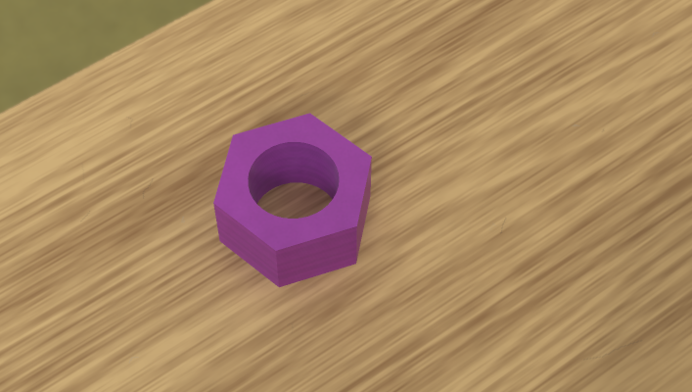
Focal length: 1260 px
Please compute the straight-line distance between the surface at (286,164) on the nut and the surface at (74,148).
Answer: Taking depth into account, the surface at (286,164) on the nut and the surface at (74,148) are 5.4 centimetres apart.
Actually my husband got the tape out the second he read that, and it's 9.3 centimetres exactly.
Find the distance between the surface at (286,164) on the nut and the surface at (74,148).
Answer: Between the surface at (286,164) on the nut and the surface at (74,148), the distance is 9.3 centimetres.
